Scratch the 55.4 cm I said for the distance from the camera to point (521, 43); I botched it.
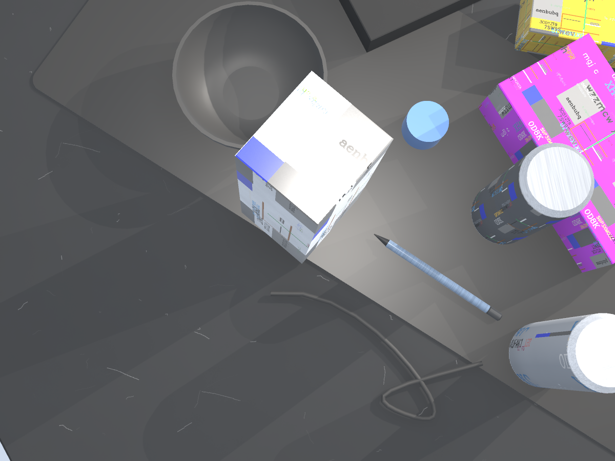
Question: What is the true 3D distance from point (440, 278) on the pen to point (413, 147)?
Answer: 11.5 cm

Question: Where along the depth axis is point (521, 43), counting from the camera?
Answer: 68.5 cm

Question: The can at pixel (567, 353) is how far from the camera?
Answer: 52.7 cm

